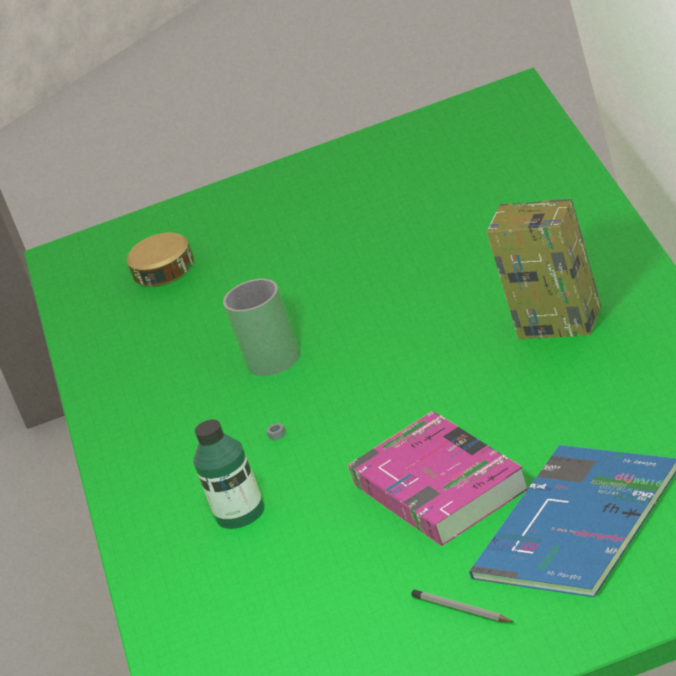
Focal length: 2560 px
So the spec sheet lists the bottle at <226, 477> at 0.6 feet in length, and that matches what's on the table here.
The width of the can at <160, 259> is 0.4 feet.
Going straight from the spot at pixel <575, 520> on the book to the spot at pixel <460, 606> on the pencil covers 0.7 feet.
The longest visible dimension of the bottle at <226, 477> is 0.6 feet.
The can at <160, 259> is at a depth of 15.4 feet.
